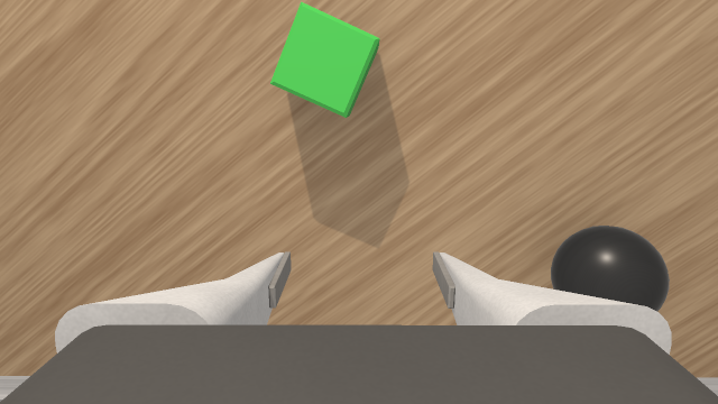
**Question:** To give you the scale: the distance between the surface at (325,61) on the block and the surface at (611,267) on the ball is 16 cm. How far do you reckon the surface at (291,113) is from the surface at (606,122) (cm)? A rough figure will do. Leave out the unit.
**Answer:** 17

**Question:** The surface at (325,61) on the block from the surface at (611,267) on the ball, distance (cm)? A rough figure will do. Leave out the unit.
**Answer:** 16

